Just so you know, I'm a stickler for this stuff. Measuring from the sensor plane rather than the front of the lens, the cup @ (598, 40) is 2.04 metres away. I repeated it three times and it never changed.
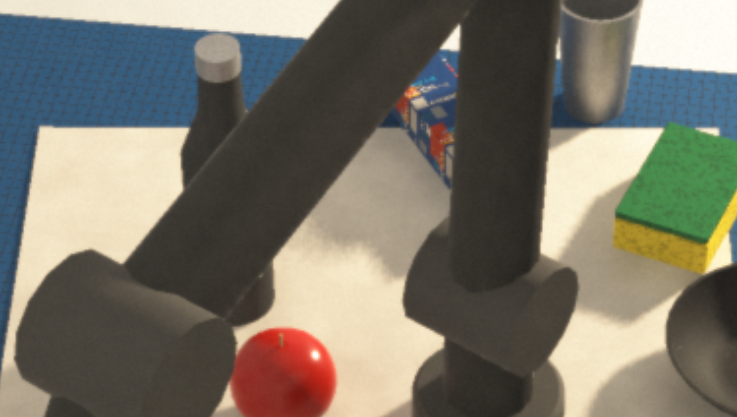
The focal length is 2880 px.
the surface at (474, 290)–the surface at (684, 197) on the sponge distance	0.28 metres
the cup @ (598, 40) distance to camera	2.04 metres
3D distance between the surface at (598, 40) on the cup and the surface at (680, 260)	0.17 metres
